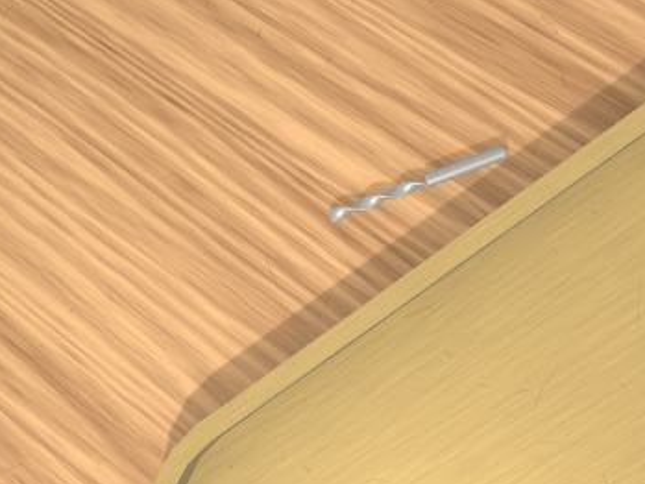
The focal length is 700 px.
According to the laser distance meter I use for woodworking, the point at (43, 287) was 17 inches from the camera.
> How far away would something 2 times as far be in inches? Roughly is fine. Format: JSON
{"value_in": 34}
